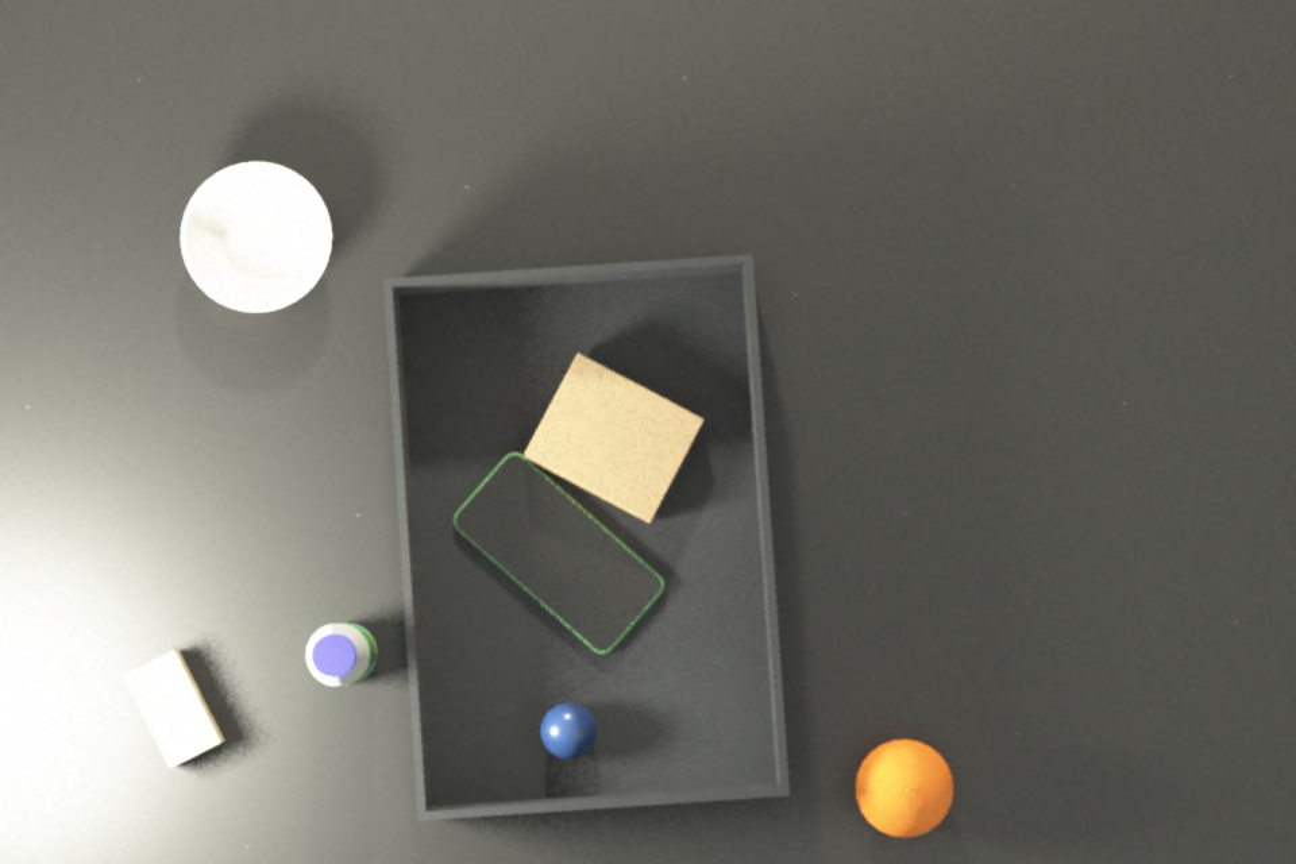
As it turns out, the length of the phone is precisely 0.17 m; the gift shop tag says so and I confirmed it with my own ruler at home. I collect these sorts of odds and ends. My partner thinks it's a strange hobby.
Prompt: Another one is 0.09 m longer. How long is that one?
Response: 0.26 m

